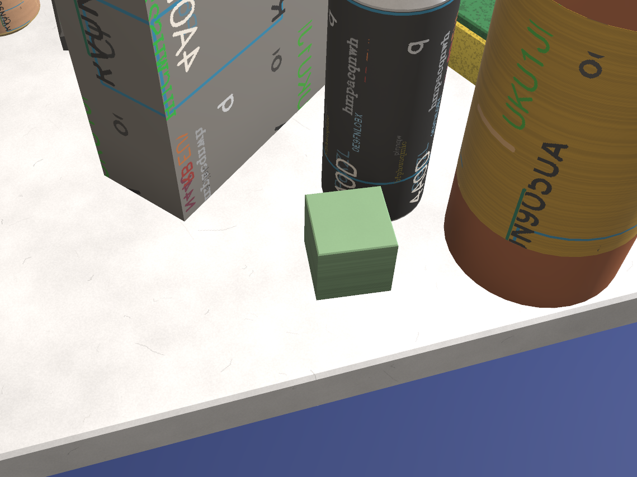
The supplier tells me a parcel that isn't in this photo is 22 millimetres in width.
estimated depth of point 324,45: 432 millimetres
